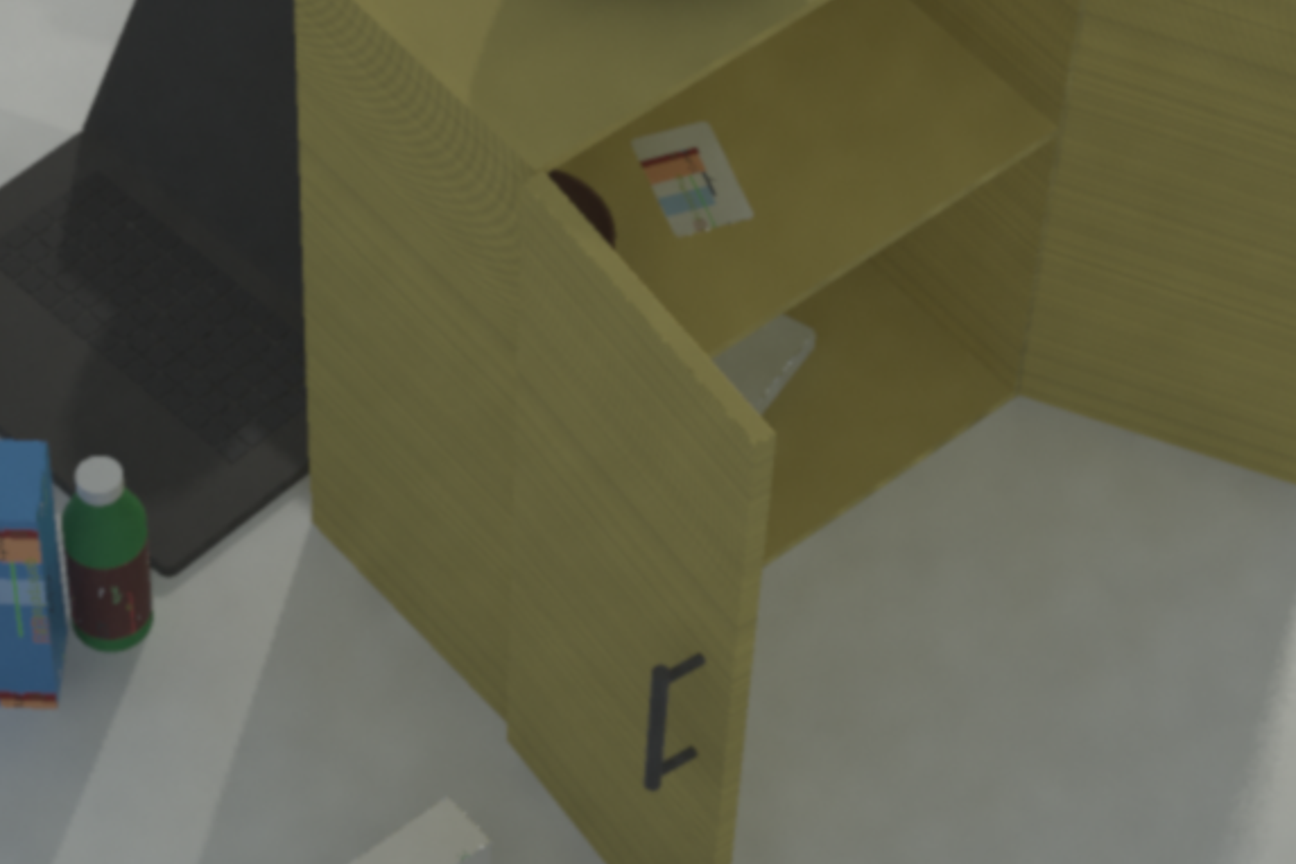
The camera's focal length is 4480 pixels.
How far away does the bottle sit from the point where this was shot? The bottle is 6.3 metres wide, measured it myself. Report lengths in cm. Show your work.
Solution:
6.3 metres can't be right, so I'll go by the picture.
Real size ~ 5.4 cm
Endpoints: (63, 558), (147, 551)
Size in pixels = sqrt((147 - 63)**2 + (558 - 551)**2) = 84 px
Distance from the camera = focal length * real size / size in pixels = 4480 * 5.4 / 84 = 288.0 cm
